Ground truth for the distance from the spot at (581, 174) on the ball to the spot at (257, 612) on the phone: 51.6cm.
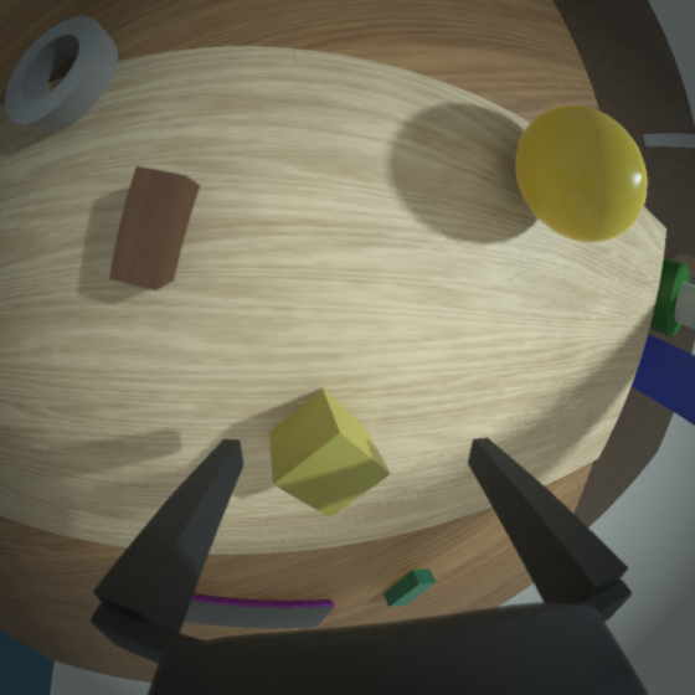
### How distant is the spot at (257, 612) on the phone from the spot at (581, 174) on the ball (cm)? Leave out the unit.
51.6

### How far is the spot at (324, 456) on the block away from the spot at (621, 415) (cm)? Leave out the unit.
391

